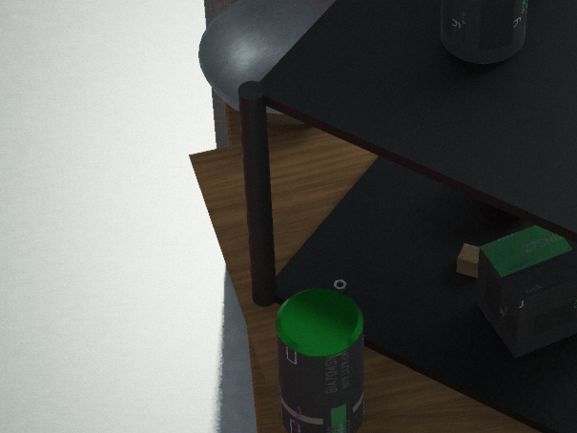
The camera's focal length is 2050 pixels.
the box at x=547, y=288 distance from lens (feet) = 5.3
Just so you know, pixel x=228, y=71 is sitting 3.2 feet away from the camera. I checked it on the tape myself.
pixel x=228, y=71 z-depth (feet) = 3.2
